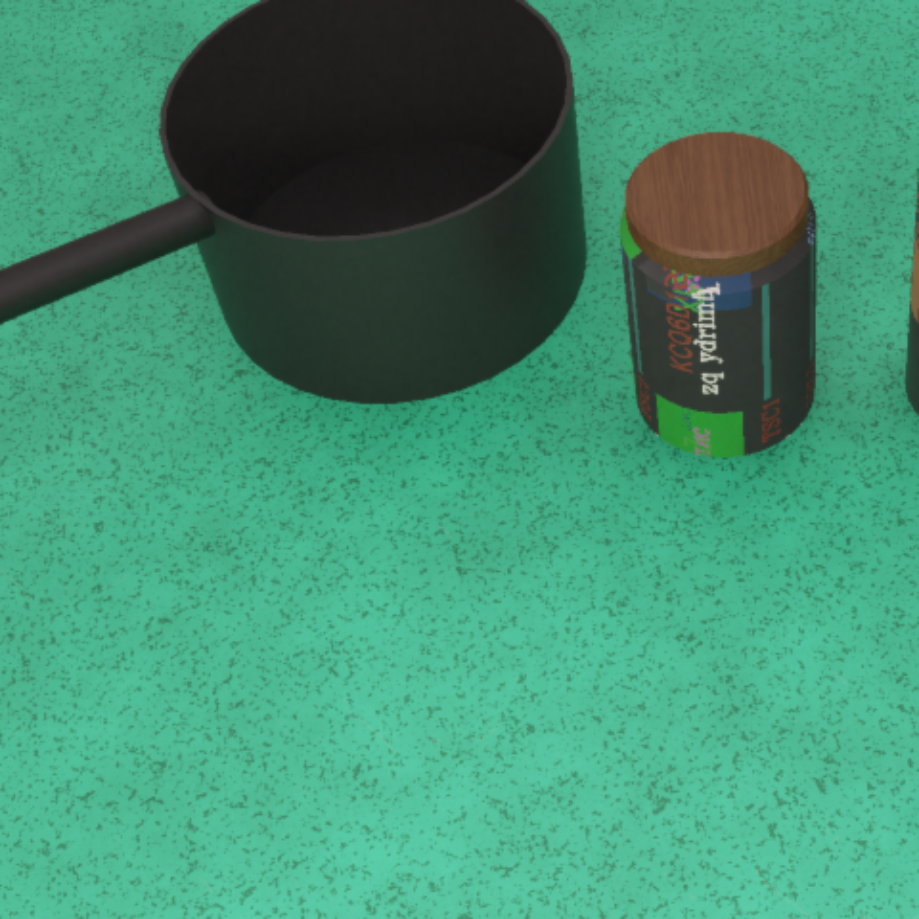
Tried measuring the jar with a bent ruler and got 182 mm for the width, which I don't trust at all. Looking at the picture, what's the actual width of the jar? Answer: Just about 83 mm.
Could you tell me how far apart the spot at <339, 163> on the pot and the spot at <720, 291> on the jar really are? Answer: It's about 324 mm.
